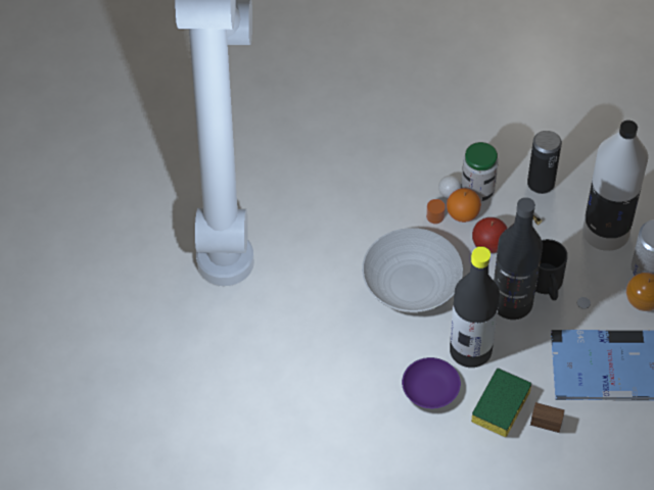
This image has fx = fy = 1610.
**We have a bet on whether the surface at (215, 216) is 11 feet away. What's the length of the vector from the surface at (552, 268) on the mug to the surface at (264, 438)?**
1.9 feet

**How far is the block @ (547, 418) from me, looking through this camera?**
9 feet

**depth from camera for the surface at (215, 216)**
9.2 feet

